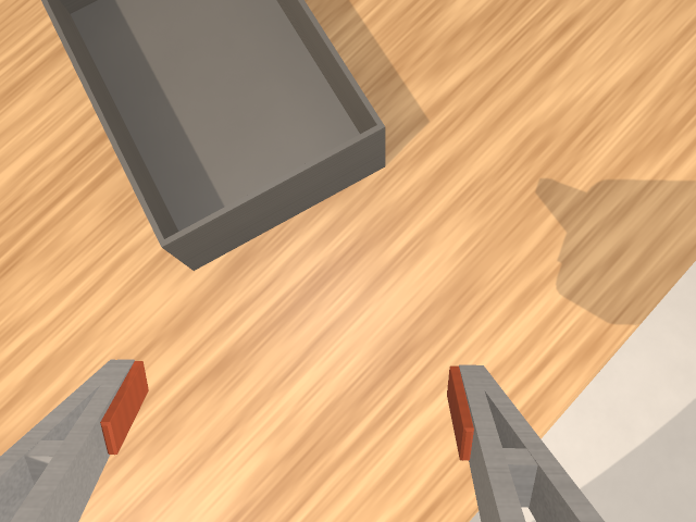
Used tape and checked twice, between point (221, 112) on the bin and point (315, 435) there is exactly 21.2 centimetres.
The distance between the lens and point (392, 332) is 34.1 centimetres.
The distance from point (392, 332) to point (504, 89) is 17.3 centimetres.
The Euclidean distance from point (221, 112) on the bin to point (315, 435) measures 21.2 centimetres.
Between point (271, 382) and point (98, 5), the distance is 28.9 centimetres.
